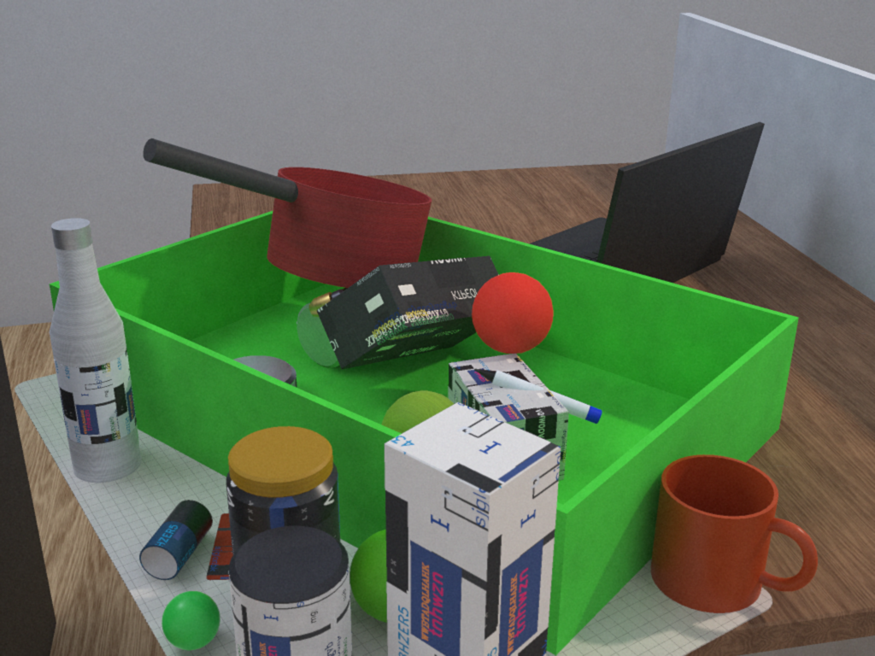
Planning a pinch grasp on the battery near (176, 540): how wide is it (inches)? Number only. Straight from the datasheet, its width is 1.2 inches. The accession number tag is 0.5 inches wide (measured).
1.2
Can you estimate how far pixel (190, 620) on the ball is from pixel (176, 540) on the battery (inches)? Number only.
3.7
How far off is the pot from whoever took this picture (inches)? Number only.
39.2
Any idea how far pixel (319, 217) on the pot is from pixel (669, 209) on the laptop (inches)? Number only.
16.9
